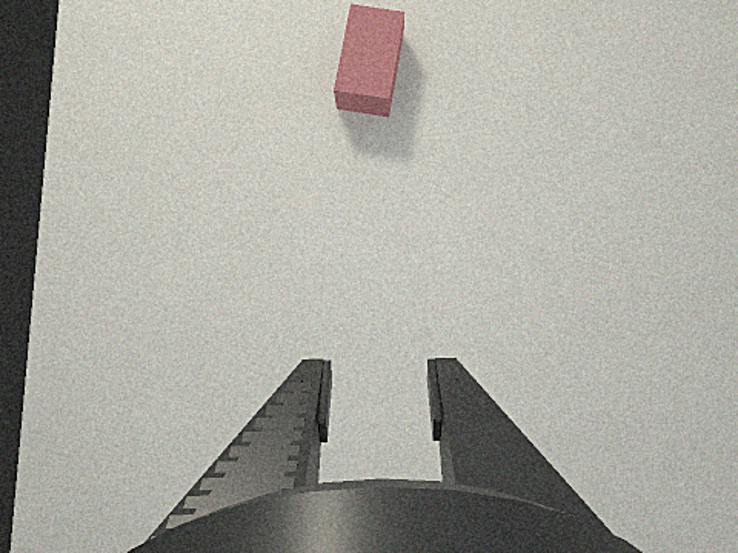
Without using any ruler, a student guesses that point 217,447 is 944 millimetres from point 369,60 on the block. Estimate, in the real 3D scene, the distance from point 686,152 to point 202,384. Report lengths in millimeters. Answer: 275 millimetres.
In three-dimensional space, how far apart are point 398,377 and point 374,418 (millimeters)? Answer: 23 millimetres.
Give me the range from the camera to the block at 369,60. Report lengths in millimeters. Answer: 321 millimetres.
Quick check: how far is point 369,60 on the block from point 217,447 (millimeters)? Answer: 205 millimetres.
